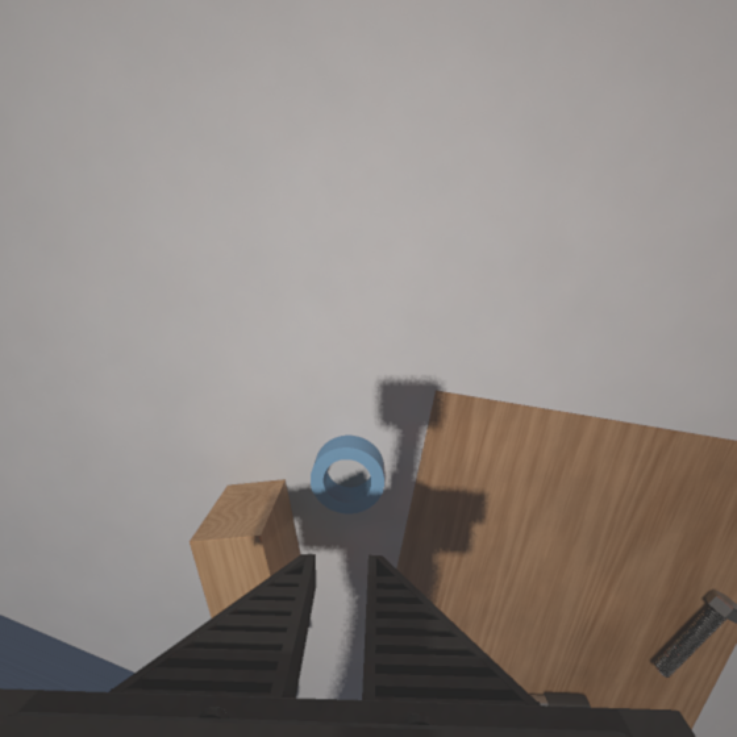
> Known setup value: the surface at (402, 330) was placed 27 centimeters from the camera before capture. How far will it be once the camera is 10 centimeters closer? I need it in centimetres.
17 centimeters.
